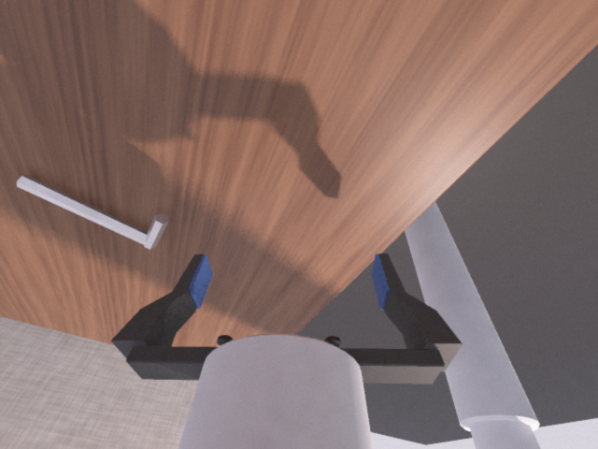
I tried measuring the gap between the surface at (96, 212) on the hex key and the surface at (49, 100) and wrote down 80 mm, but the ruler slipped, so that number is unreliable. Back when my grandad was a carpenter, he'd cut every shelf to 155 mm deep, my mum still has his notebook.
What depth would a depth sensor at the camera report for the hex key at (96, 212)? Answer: It's roughly 172 mm from the lens.
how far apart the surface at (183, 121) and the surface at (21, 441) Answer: My estimate is 613 mm.
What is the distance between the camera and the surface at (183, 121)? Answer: The camera is 129 mm from the surface at (183, 121).
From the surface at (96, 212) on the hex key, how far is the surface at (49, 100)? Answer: Estimated: 69 mm.
